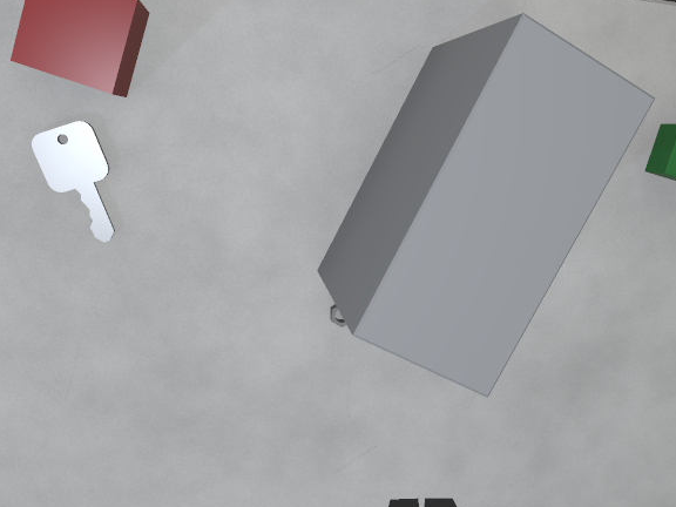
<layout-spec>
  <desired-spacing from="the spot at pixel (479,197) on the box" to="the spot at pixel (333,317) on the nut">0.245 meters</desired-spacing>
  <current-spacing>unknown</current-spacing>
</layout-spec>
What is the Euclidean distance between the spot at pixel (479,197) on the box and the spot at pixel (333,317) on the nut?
0.116 meters
